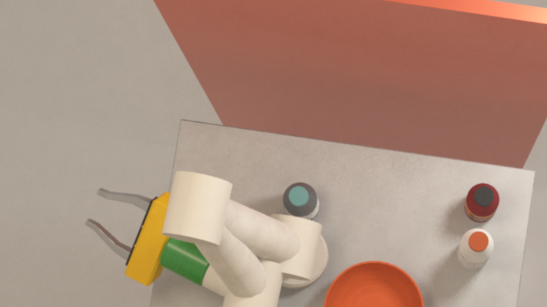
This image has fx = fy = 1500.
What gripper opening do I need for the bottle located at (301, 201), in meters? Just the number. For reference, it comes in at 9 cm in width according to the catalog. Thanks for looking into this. 0.09
